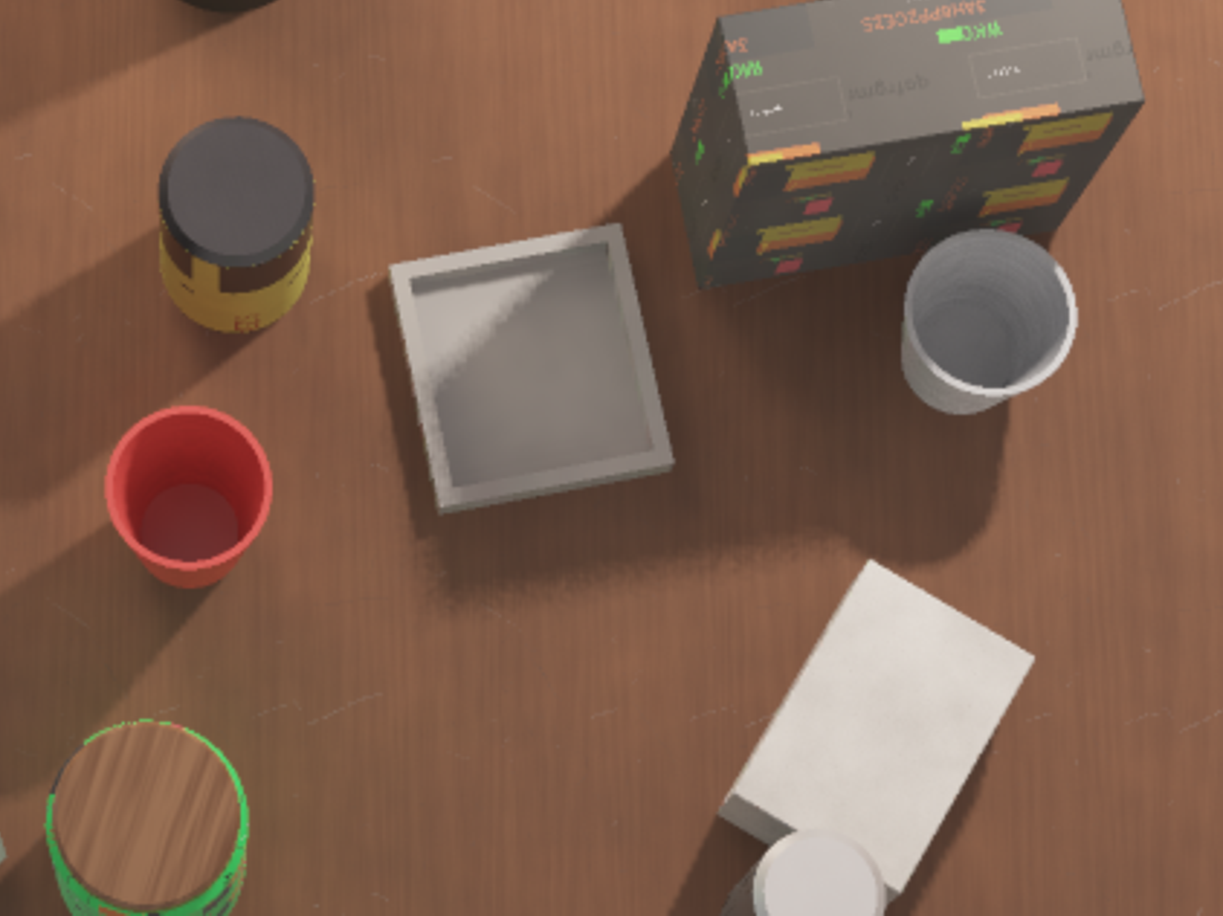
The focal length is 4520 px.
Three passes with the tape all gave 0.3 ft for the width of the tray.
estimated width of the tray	0.3 ft
